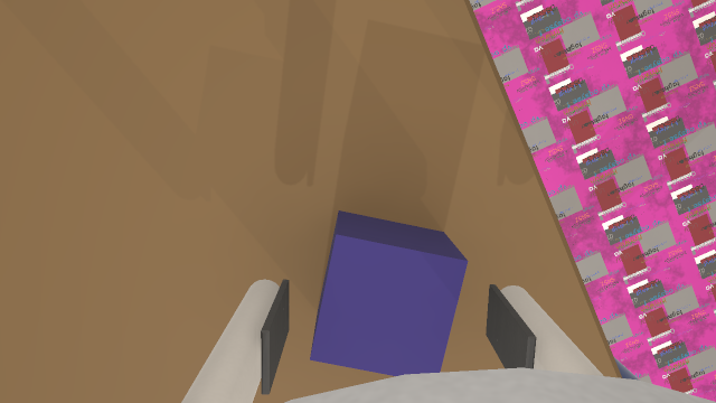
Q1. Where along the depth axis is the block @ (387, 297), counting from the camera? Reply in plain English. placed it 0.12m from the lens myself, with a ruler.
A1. Relative to the camera, the block @ (387, 297) sits at a depth of 0.12m.

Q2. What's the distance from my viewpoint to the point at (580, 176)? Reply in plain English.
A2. The point at (580, 176) sits 0.964m from the camera.

